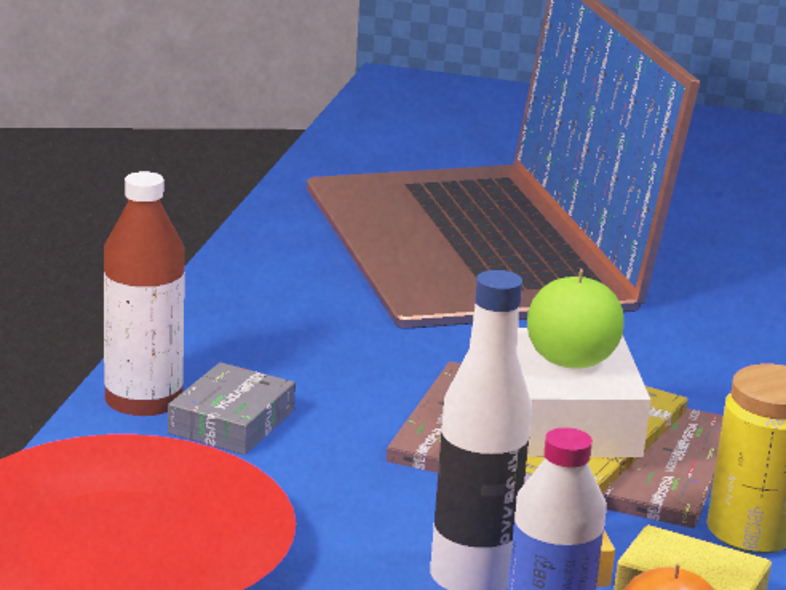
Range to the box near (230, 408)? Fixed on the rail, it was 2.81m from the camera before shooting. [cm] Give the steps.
Distance = 281.0 cm (from the question)
No estimate is needed, so the answer is 281.0 cm.
